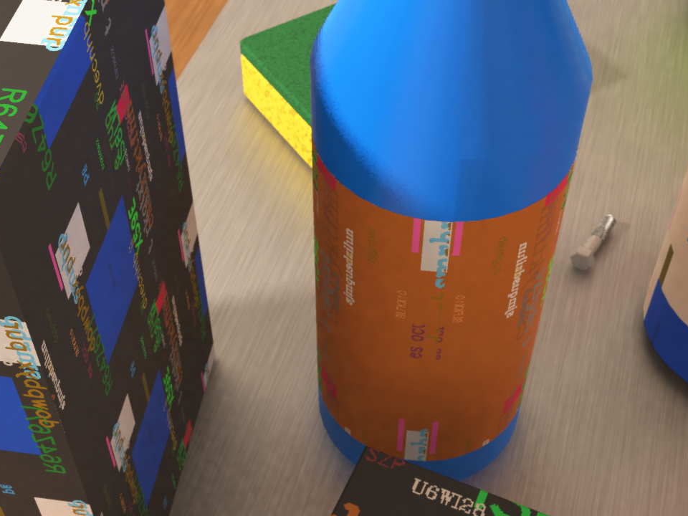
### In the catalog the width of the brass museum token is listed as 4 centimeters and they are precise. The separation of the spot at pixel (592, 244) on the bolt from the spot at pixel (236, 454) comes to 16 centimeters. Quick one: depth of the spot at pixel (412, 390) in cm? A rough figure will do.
~32 centimeters

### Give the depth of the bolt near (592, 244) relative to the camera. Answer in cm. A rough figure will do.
~42 centimeters

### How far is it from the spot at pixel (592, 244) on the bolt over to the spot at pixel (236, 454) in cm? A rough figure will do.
16 centimeters

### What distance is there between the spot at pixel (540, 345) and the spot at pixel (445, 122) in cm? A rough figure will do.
~17 centimeters

